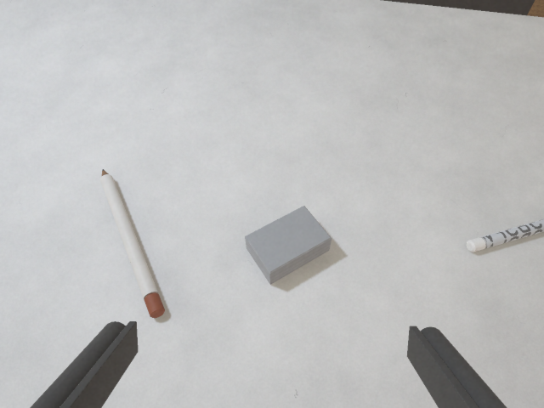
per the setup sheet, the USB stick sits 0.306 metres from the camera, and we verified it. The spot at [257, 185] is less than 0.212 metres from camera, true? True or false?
false
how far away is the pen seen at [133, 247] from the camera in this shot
0.214 metres
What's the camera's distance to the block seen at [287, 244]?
0.206 metres
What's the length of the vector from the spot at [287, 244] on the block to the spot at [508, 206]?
0.15 metres
